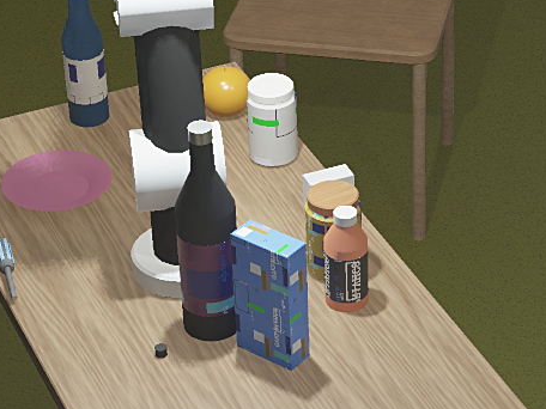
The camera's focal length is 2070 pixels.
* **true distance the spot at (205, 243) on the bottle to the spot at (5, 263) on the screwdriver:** 1.1 feet.
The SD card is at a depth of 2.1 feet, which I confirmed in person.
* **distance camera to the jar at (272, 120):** 9.6 feet.
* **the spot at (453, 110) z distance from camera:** 15.2 feet.
